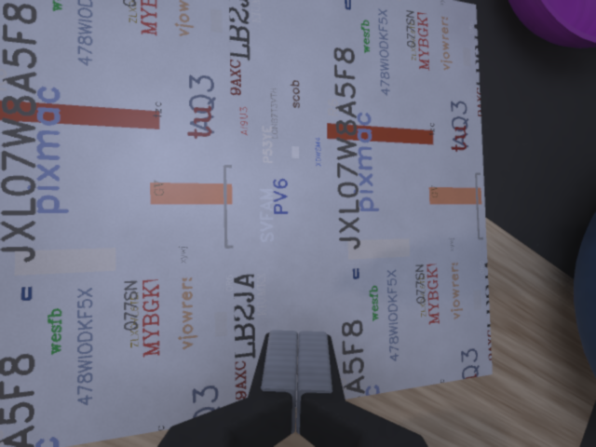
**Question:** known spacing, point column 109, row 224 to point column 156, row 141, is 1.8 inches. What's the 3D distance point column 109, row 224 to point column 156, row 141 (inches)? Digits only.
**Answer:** 1.8

